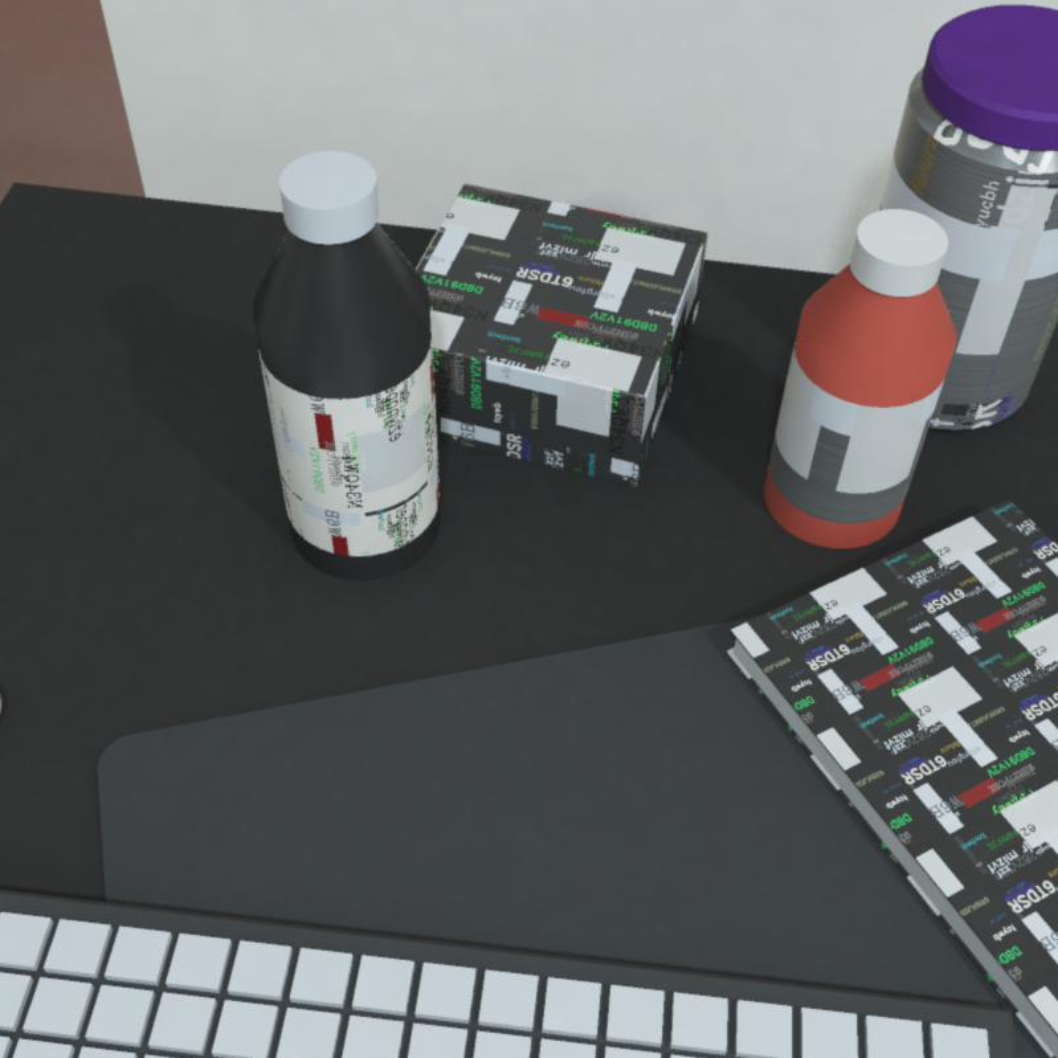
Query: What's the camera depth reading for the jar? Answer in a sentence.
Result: The jar is at a depth of 50.3 cm.
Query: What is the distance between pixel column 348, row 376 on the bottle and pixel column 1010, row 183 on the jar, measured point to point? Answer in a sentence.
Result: The direct distance between pixel column 348, row 376 on the bottle and pixel column 1010, row 183 on the jar works out to 24.2 cm.
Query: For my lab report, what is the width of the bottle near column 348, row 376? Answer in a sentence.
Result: In reality, the bottle near column 348, row 376 is 5.8 cm wide.
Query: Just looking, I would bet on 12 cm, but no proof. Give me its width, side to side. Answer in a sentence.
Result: The span of the bottle near column 348, row 376 from edge to edge is 5.8 cm.
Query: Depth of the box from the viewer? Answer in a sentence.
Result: Relative to the camera, the box sits at a depth of 56.8 cm.
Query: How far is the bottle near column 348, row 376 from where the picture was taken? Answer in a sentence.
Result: The distance between the lens and the bottle near column 348, row 376 is 47 cm.
